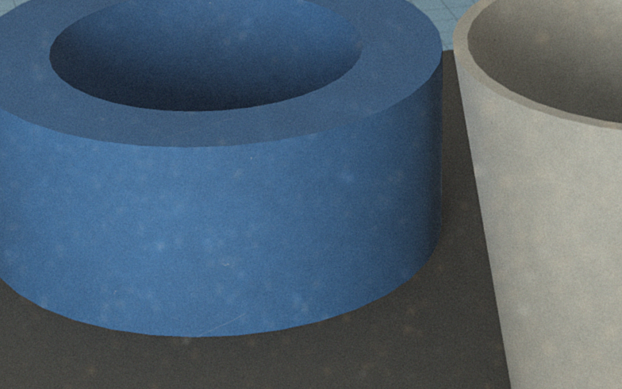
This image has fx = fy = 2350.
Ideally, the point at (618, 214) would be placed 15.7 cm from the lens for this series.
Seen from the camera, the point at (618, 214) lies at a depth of 45.1 cm.
